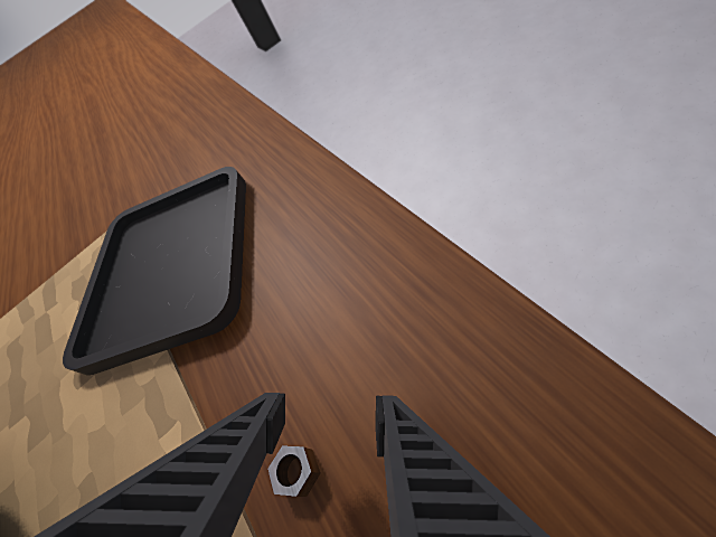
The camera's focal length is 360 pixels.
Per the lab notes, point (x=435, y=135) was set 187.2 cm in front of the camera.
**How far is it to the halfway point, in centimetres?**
That would be 93.6 cm.

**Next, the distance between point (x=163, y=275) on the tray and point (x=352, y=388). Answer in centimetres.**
I get 17.8 cm.

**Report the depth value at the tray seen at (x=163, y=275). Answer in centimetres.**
It's 27.3 cm away.

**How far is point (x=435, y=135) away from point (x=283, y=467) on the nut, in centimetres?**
Straight line: 192.3 cm.

